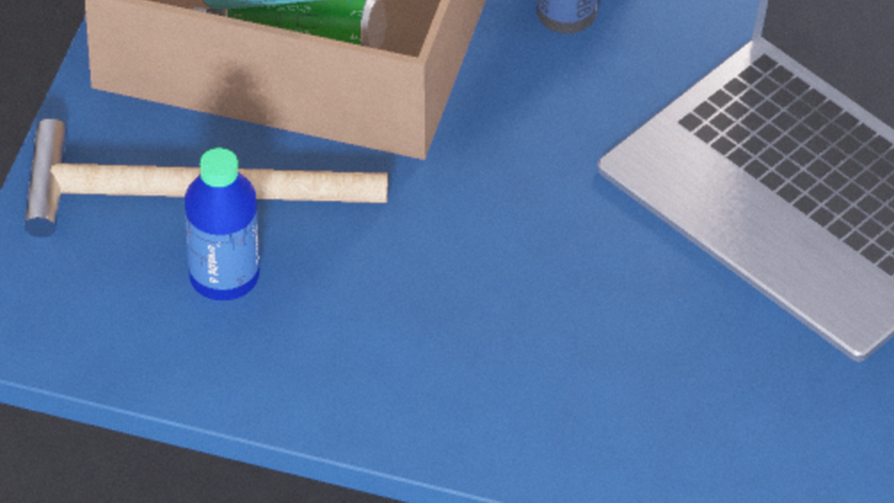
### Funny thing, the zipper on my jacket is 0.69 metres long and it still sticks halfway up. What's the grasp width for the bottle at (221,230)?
I'd put it at 0.06 metres.

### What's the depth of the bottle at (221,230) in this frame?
It's about 4.31 metres away.

